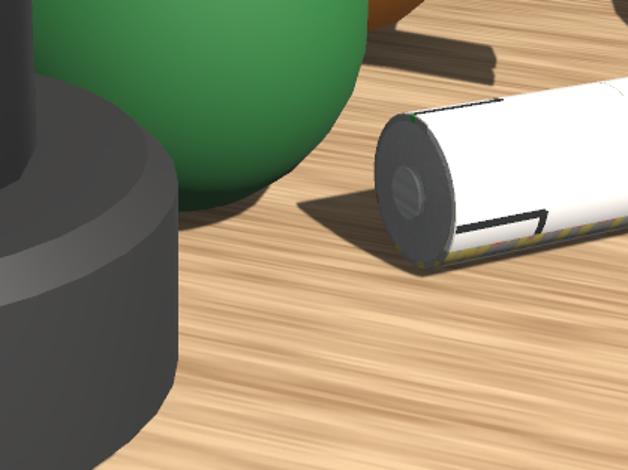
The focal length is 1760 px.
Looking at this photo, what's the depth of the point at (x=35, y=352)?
21cm
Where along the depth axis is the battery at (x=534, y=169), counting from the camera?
28.3cm
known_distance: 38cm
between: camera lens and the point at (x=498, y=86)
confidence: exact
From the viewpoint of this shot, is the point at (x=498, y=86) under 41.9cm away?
yep
